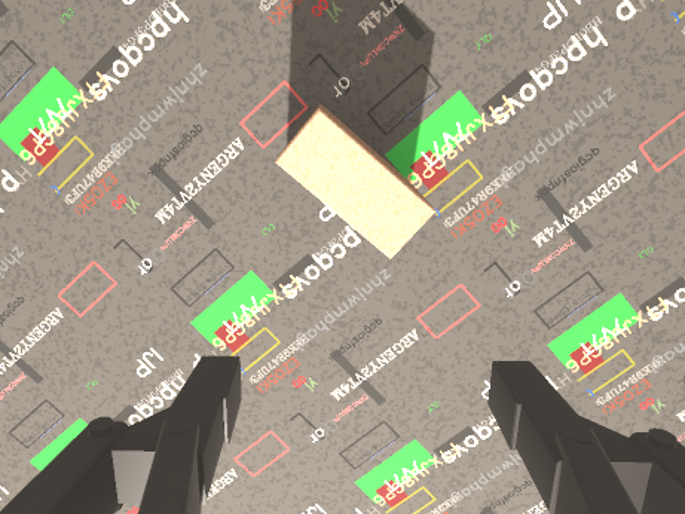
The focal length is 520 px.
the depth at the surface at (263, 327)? I'd estimate 327 mm.
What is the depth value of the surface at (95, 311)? Approximately 320 mm.
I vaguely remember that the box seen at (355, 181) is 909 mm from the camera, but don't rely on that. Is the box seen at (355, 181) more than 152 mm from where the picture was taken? yes
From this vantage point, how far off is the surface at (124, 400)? It's 340 mm away.
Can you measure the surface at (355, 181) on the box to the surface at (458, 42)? approx 112 mm
